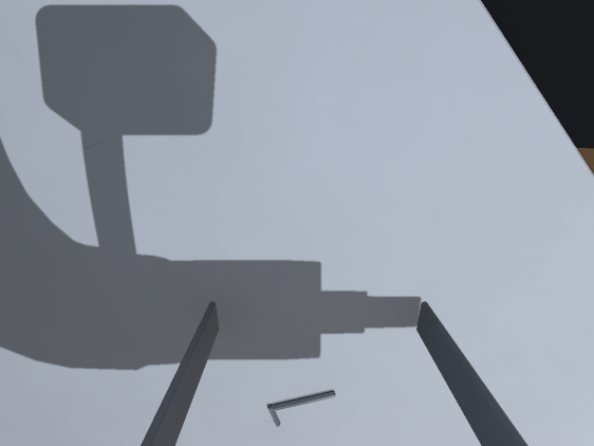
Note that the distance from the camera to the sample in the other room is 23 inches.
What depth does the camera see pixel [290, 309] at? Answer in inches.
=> That's 5.8 inches.
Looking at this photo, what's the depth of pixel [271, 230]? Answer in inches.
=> Depth: 5.3 inches.
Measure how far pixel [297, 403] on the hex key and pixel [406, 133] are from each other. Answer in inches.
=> 6.5 inches
